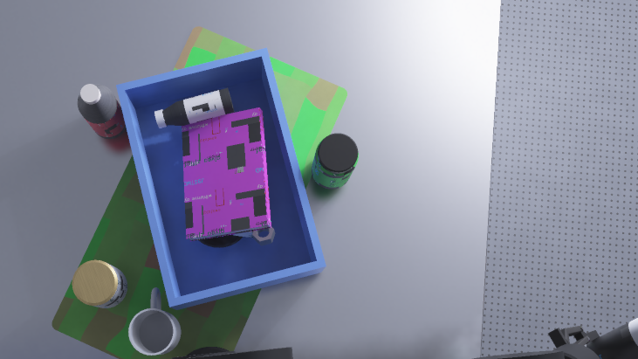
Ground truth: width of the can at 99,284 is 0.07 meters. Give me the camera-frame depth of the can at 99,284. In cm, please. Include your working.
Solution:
Real size = 7.0 cm (your figure)
Edge pixels: (90, 304), (109, 265)
Apparent size = sqrt((109 - 90)^2 + (304 - 265)^2) = 43 px
Focal length ≈ 850 px
Distance from the camera = focal length * real size / apparent size = 850 * 7.0 / 43 = 138.4 cm
